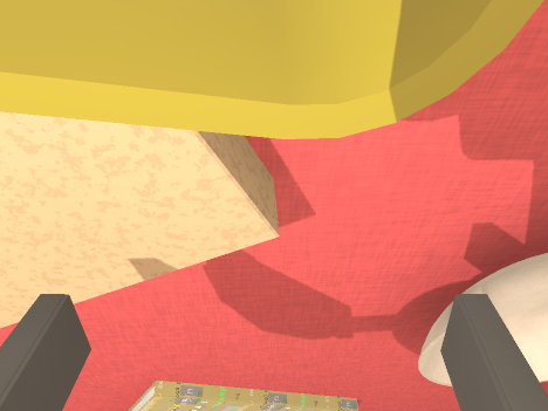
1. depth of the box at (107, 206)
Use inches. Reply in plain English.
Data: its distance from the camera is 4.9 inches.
4.9 inches from the camera.
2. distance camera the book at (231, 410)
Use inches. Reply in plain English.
Depth: 13.8 inches.
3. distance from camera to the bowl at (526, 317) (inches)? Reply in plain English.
The camera is 10.6 inches from the bowl at (526, 317).
